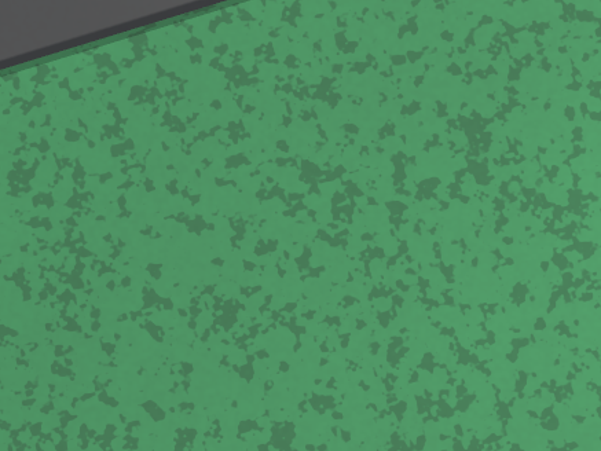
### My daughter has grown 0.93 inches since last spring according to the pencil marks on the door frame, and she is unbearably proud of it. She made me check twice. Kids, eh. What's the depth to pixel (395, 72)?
About 22.5 inches

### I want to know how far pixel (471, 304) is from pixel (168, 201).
About 1.3 inches

